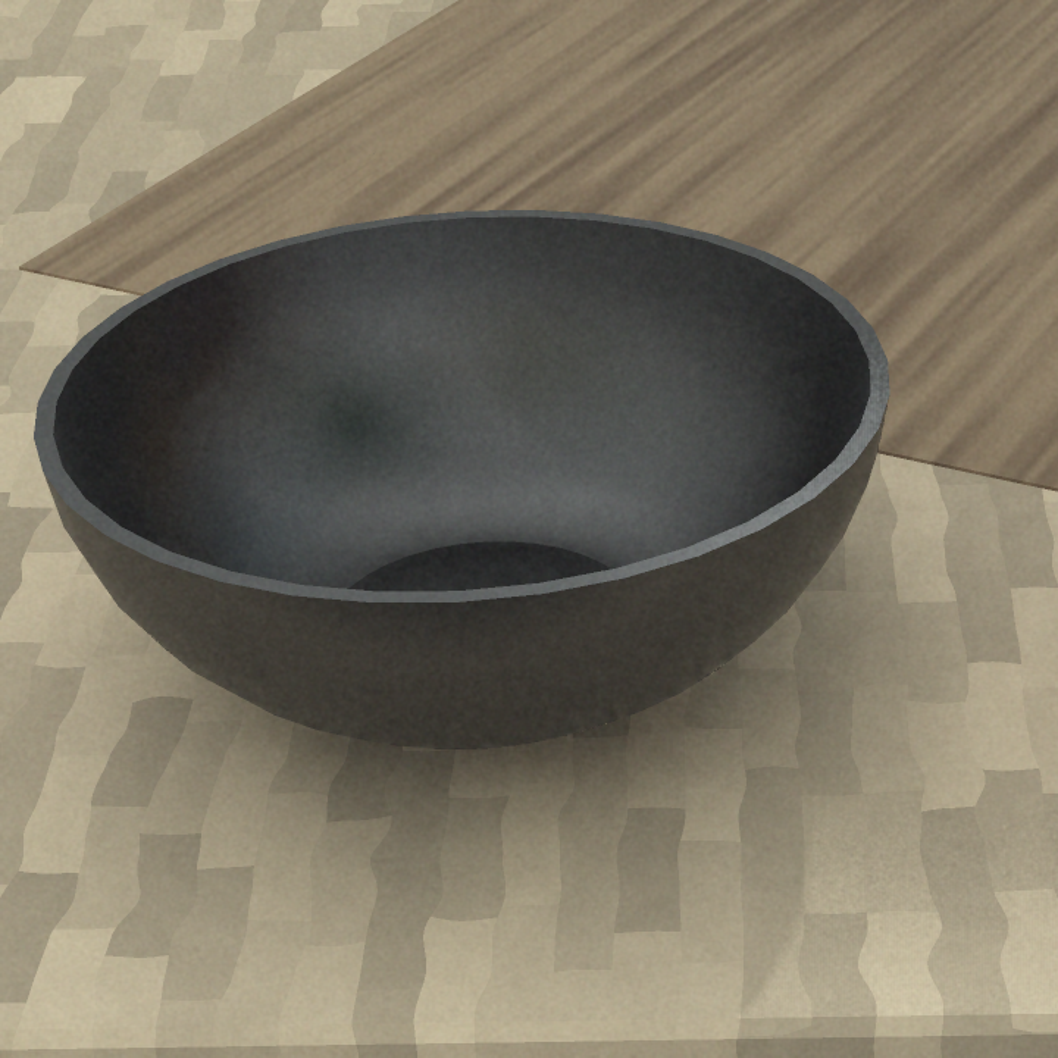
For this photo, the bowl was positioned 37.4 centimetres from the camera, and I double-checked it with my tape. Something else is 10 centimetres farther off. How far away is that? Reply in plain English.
It works out to 47.4 centimetres.

